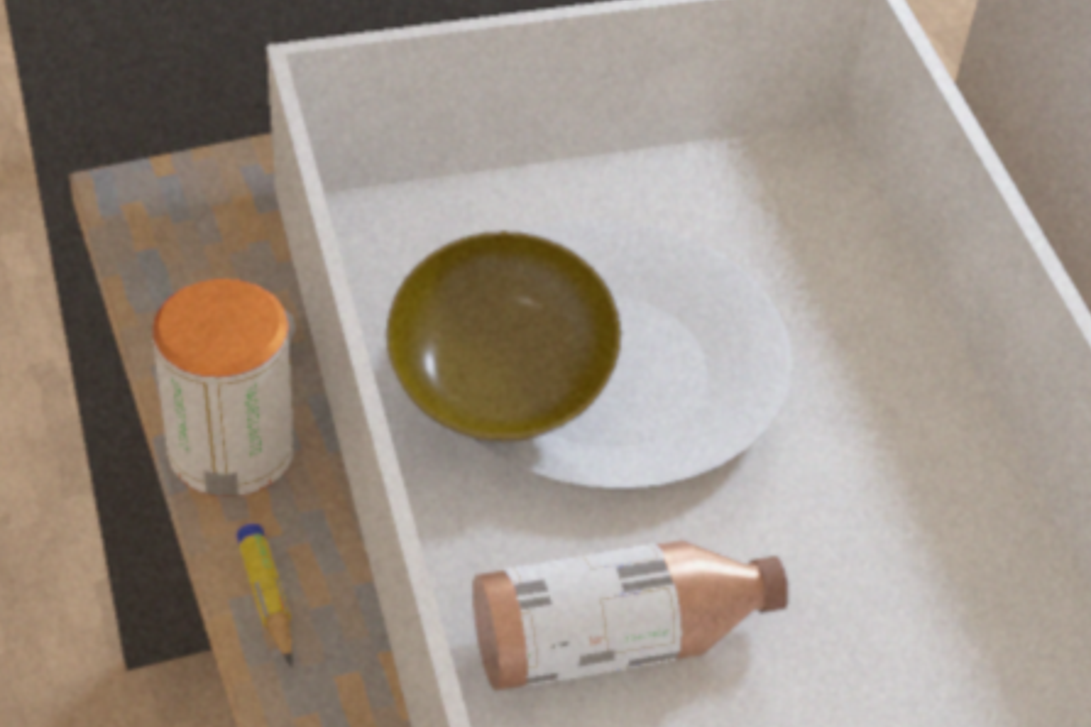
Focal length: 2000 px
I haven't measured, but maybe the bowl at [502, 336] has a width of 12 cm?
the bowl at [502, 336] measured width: 13 cm.
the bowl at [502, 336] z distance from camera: 119 cm.
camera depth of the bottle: 104 cm.
